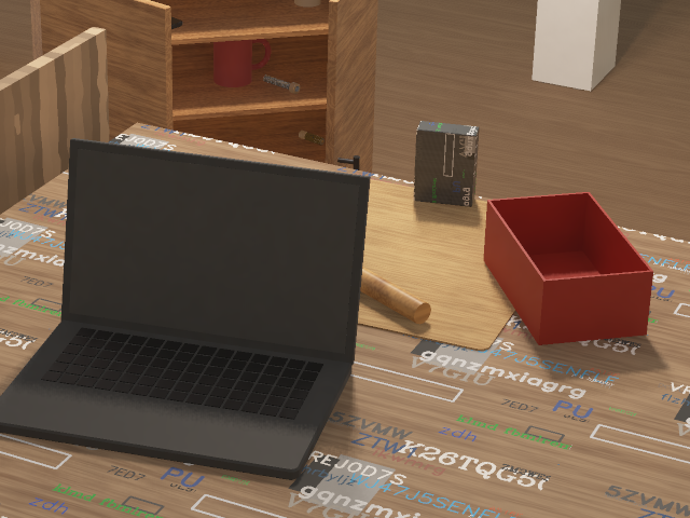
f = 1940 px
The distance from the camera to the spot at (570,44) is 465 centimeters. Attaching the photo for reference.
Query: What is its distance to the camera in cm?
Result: 465 centimeters.
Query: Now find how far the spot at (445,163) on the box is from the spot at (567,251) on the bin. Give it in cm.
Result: 20 centimeters.
